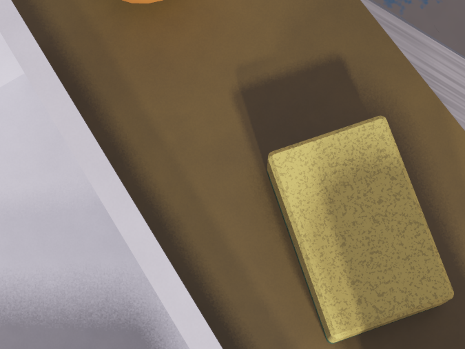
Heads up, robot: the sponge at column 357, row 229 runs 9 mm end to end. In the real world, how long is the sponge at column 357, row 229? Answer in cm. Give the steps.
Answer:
9 mm can't be right, so I'll go by the picture.
Distance from the camera ≈ 46.9 cm
Endpoints: (325, 134), (392, 322)
Span in pixels = √((392 − 325)² + (322 − 134)²) = 200 px
Focal length ≈ 1070 px
Physical span = distance from the camera × span in pixels ÷ focal length = 46.9 × 200 ÷ 1070 = 8.8 cm
